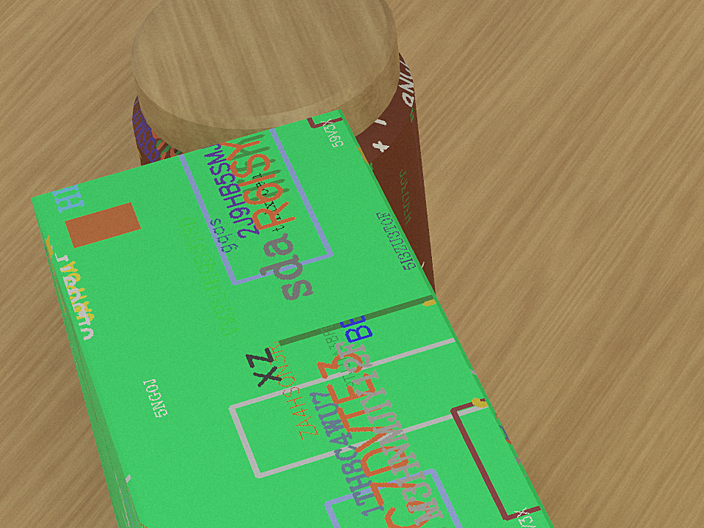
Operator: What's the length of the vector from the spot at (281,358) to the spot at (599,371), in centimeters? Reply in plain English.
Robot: Straight-line distance, the spot at (281,358) to the spot at (599,371): 28.6 centimetres.
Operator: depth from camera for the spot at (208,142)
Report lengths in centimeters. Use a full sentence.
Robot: The camera is separated from the spot at (208,142) by 51.9 centimetres.
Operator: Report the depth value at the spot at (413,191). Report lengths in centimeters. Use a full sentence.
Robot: The range from the camera to the spot at (413,191) is 55.1 centimetres.
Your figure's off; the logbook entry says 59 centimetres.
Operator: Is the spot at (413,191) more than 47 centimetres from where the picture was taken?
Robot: yes
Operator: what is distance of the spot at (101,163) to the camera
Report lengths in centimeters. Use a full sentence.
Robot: Seen from the camera, the spot at (101,163) lies at a depth of 79.1 centimetres.
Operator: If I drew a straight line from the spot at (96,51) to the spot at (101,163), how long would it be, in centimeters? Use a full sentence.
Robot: In the real scene, the spot at (96,51) and the spot at (101,163) are separated by 6.2 centimetres, point to point.
